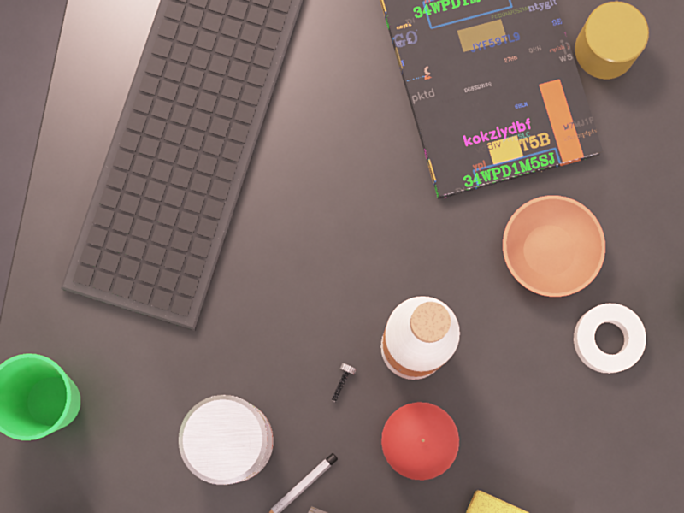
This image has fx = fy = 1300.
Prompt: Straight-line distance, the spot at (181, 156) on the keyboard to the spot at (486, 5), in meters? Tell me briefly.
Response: About 0.323 metres apart.

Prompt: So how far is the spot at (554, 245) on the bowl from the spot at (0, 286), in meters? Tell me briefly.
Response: Roughly 1.066 metres.

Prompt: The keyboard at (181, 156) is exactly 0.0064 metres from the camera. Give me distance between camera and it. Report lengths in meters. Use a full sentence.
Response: About 1.213 metres, going by the photo. Is 0.0064 metres a typo?

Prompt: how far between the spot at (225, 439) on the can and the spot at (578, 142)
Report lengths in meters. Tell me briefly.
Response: Straight line: 0.433 metres.

